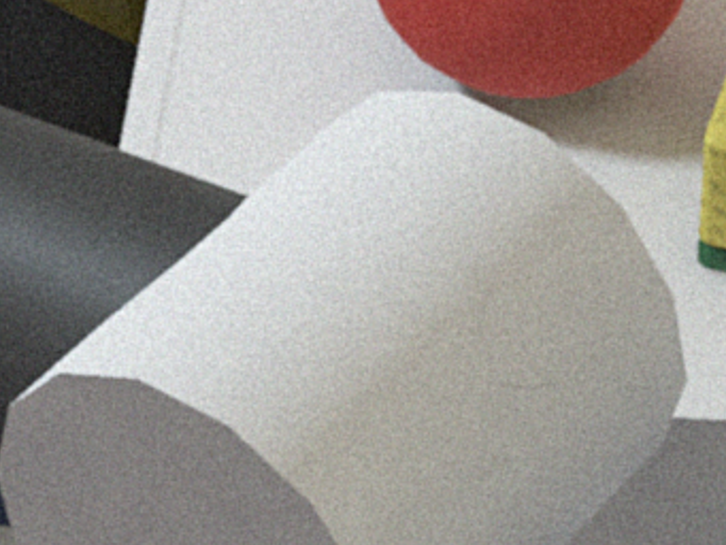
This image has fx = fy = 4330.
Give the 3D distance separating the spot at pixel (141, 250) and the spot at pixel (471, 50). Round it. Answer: About 35 centimetres.
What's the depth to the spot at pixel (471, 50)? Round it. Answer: It's 93 centimetres away.
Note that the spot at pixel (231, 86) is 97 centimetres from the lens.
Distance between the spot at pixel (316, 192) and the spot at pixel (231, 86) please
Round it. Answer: I get 39 centimetres.
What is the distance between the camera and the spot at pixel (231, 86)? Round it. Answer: That's 97 centimetres.
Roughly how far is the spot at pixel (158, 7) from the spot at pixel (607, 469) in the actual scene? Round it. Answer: I get 42 centimetres.
